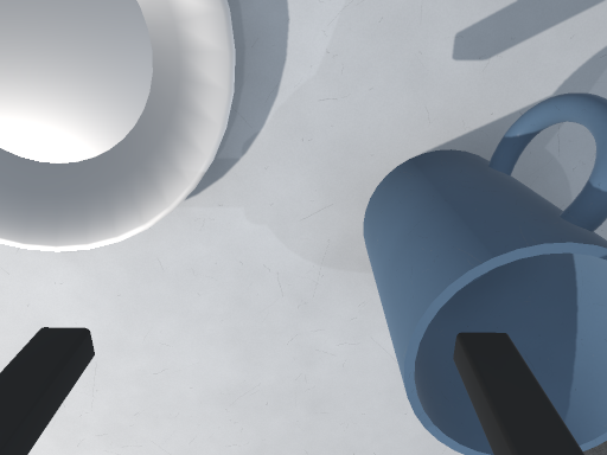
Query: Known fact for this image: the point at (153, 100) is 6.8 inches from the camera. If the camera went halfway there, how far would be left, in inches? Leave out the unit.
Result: 3.4
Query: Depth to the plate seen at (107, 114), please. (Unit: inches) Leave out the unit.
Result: 6.9
